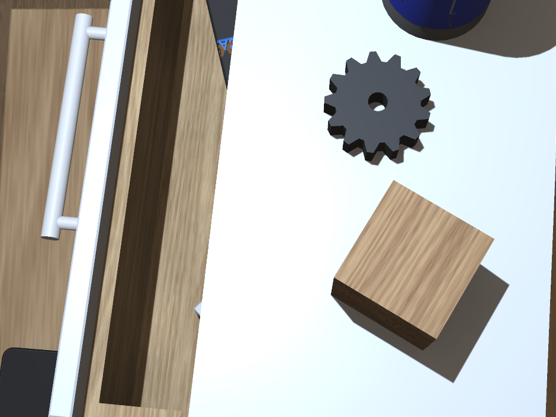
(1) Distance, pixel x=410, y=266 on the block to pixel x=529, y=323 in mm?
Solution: 86
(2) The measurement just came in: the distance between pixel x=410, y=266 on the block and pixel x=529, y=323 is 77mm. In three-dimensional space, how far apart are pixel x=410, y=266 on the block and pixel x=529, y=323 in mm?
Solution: 77
